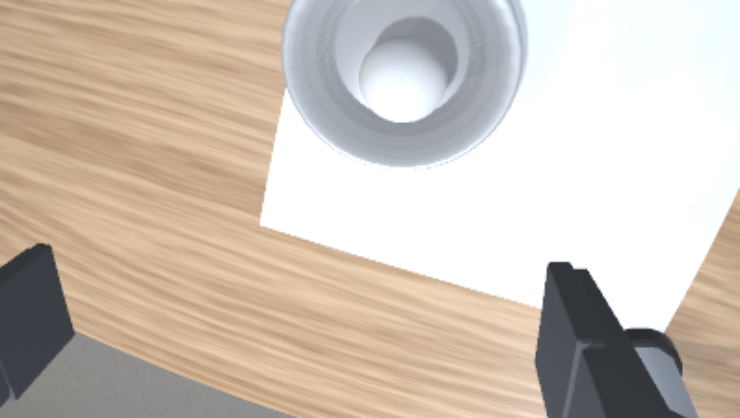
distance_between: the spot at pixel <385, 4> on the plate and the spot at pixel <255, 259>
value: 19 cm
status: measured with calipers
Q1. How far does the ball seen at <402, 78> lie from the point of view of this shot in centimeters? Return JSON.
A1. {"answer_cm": 27.1}

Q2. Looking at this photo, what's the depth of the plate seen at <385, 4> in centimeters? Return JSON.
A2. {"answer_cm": 30.2}

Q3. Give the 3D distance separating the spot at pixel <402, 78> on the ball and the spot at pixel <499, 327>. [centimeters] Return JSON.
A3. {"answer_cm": 19.2}

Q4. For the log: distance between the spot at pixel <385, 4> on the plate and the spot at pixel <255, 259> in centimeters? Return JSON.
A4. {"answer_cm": 19}

